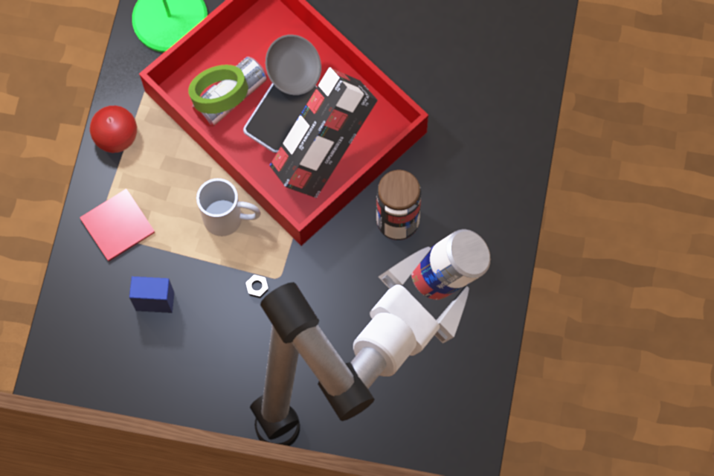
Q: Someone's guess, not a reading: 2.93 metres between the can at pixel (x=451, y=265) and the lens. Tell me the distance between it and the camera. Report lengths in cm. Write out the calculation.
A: Real size ≈ 7.3 cm
Edge pixels: (436, 243), (464, 286)
Apparent size = sqrt((464 - 436)^2 + (286 - 243)^2) = 51 px
Focal length ≈ 1610 px
Depth = focal length * real size / apparent size = 1610 * 7.3 / 51 = 230.5 cm
